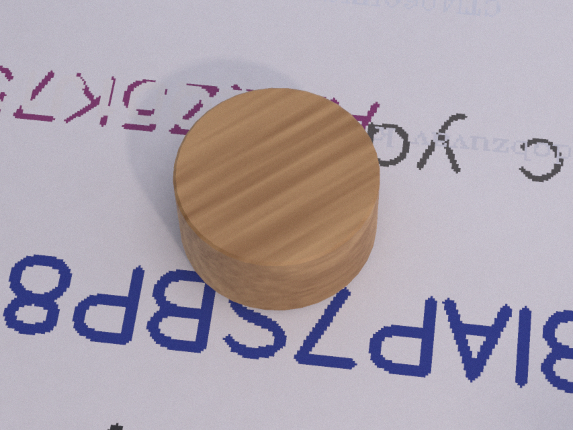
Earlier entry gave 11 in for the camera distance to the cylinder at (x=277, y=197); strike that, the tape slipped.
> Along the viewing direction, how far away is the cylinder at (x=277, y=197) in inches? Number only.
16.9
